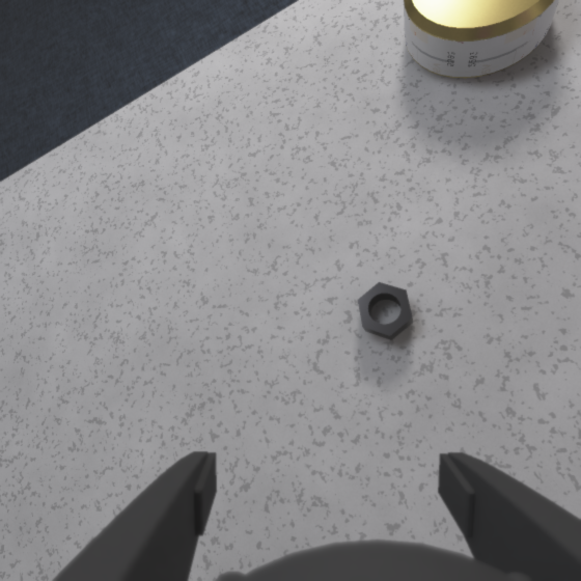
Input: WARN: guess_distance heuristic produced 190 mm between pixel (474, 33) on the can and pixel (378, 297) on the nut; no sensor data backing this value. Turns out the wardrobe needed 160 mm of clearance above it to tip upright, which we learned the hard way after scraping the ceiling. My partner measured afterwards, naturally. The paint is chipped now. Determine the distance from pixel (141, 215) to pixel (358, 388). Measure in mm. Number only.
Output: 199
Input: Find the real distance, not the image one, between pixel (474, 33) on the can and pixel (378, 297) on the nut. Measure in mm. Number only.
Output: 152
